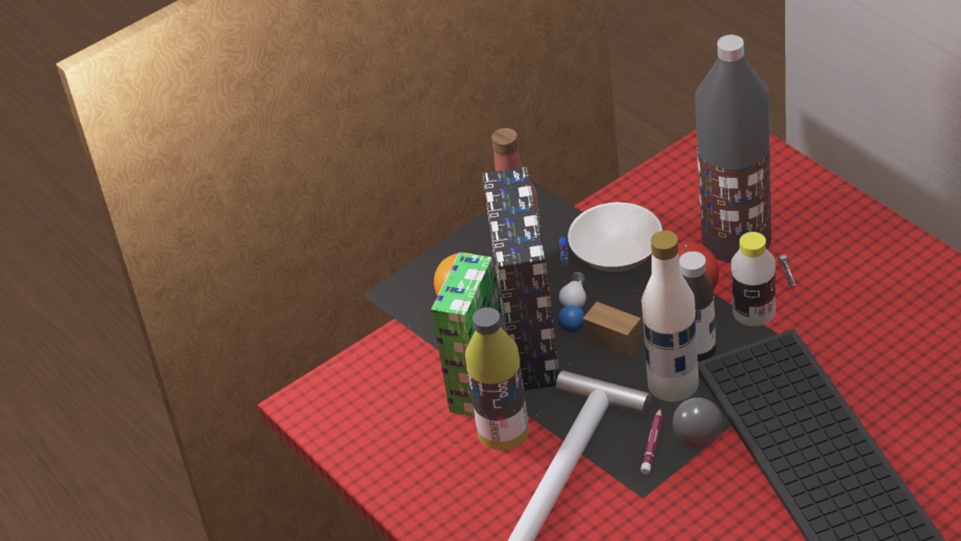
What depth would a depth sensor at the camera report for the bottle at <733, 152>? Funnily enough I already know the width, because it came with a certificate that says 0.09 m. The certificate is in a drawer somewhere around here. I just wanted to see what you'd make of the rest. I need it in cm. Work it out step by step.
Actual size: about 9.0 cm (as stated)
Edge pixels: (697, 149), (769, 148)
Size in pixels = sqrt((769 - 697)^2 + (149 - 148)^2) = 72 px
Focal length: about 2010 px
Depth = focal length * actual size / size in pixels = 2010 * 9.0 / 72 = 251.2 cm
